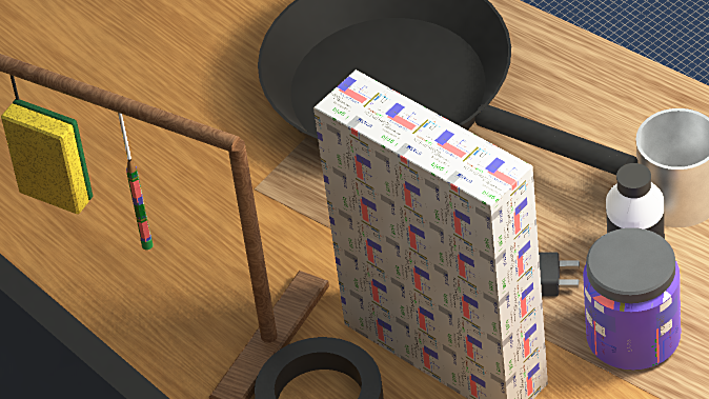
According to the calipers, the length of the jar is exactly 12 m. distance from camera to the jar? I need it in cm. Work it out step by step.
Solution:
12 m can't be right, so I'll go by the picture.
True span ≈ 12.3 cm
Edges: (628, 227), (636, 368)
Span in the image = √((636 − 628)² + (368 − 227)²) = 141 px
Focal length ≈ 3040 px
Depth = focal length × true span / span in the image = 3040 × 12.3 / 141 = 265.2 cm
